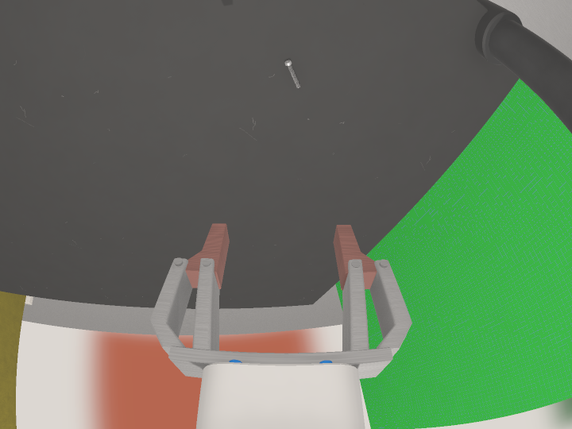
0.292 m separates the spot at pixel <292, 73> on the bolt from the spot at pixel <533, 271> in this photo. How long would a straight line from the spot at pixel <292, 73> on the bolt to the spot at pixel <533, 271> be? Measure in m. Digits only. 0.292
